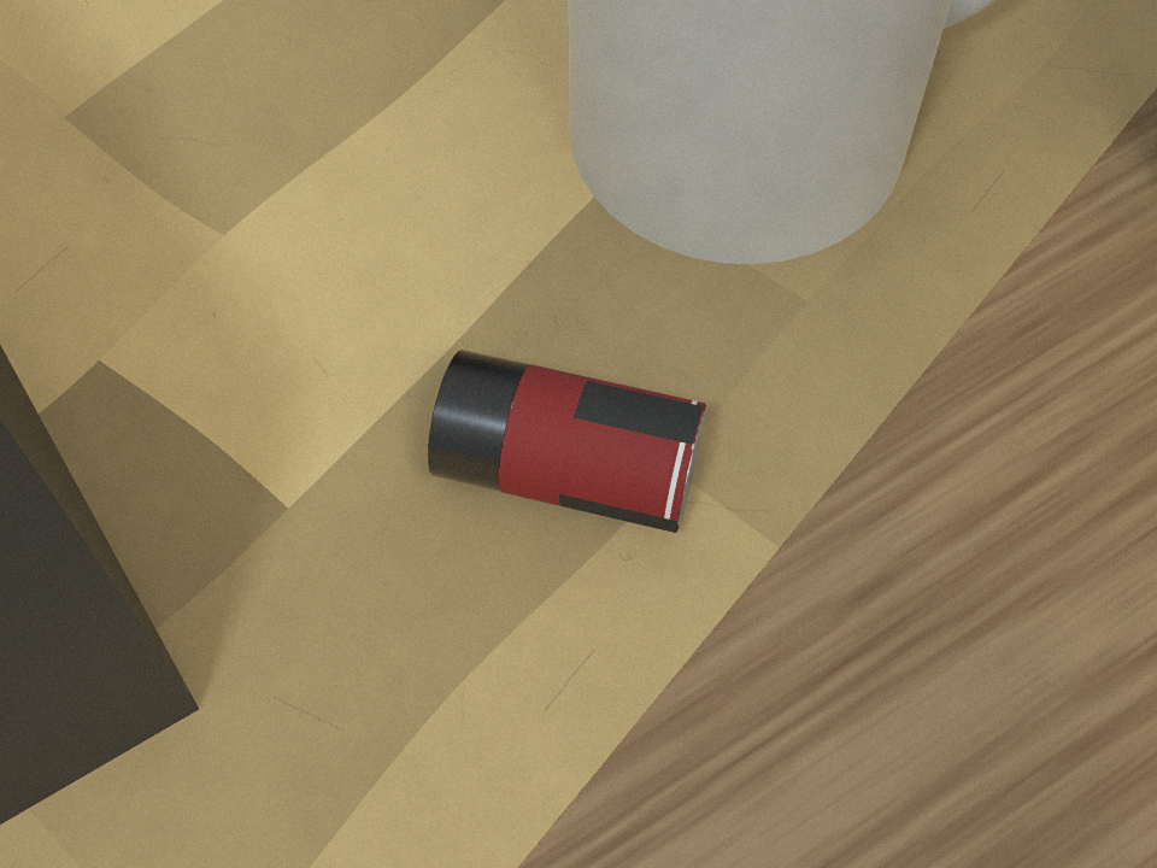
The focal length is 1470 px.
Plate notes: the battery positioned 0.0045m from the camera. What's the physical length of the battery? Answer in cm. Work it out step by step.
0.0045m can't be right, so I'll go by the picture.
Distance ≈ 27.6 cm
Opposite edges: (434, 411), (694, 468)
Size in pixels = √((694 - 434)² + (468 - 411)²) = 266 px
True size = distance × size in pixels / focal length = 27.6 × 266 / 1470 = 5.0 cm
